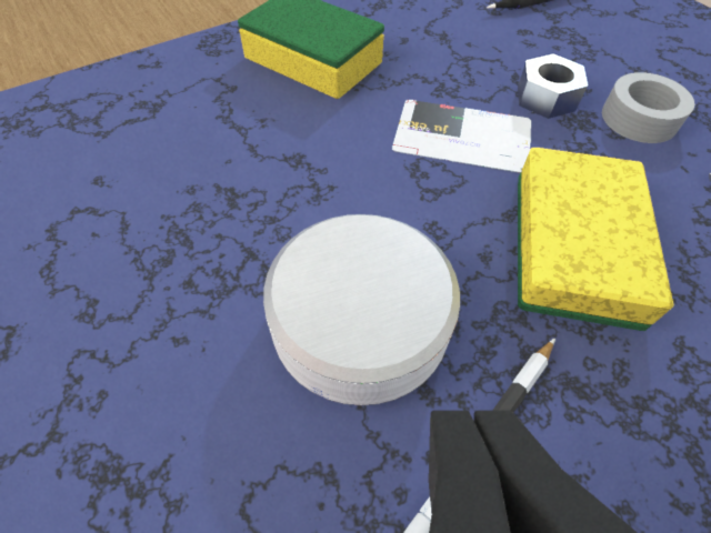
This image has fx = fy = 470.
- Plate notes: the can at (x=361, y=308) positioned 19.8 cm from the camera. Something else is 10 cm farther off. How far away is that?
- 29.8 cm
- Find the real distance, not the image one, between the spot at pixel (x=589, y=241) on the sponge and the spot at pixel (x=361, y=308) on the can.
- 12.3 cm
